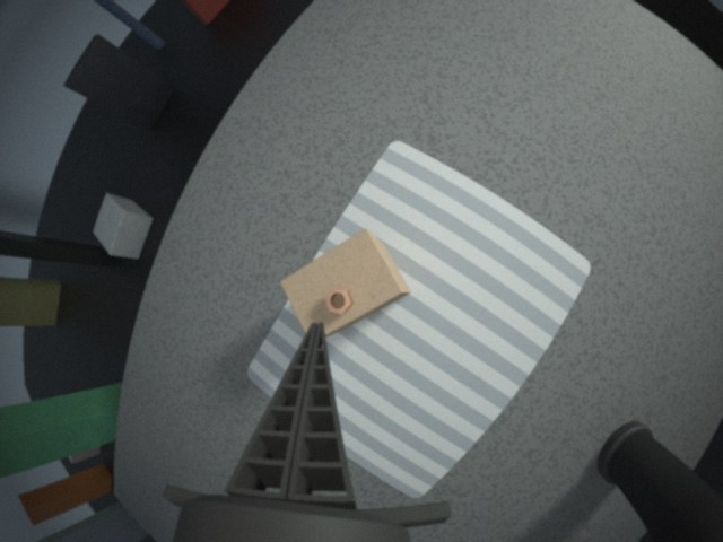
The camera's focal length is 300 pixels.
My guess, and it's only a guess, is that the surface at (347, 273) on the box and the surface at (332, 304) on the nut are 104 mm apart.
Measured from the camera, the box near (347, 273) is 247 mm away.
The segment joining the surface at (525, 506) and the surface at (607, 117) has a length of 537 mm.
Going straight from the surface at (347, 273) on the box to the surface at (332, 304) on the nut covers 28 mm.
